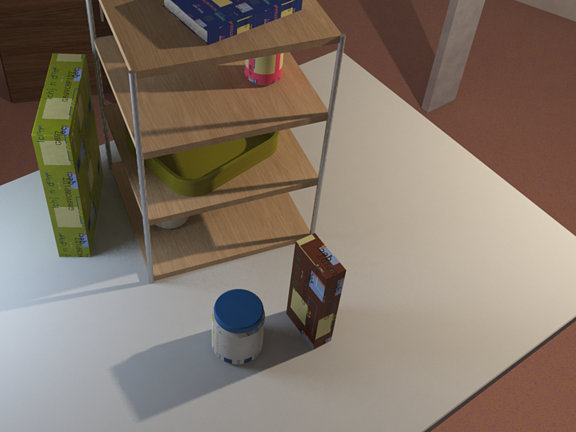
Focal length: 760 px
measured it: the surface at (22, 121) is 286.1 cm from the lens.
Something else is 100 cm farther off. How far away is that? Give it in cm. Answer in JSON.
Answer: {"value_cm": 386.1}
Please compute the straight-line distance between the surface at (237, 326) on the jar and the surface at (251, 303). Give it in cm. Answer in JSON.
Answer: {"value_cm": 4.9}
